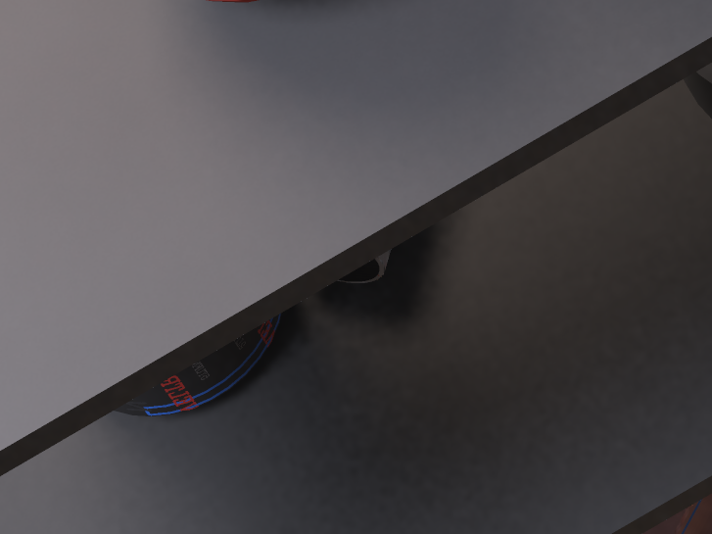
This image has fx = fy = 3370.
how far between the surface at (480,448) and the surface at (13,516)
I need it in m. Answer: 0.12 m
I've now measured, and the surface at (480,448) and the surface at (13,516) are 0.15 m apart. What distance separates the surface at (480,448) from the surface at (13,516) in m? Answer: 0.15 m
